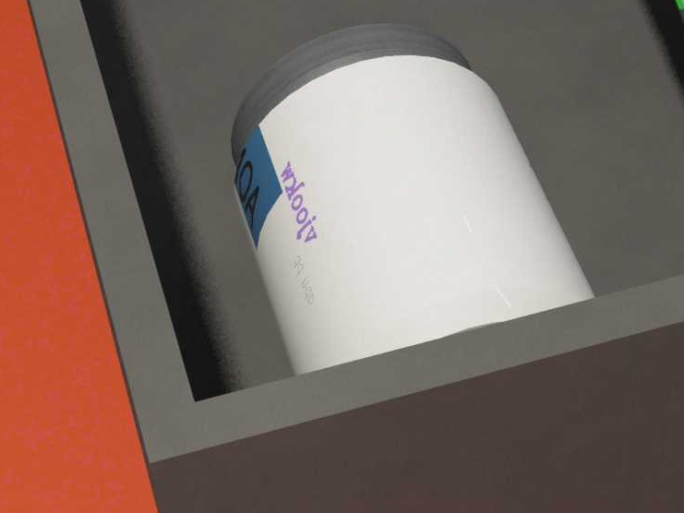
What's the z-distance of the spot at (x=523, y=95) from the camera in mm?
609 mm
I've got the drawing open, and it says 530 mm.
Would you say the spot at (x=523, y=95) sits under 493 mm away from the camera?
no
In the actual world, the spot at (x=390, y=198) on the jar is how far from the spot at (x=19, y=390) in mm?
123 mm
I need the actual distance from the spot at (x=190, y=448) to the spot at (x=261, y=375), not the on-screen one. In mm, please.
138 mm
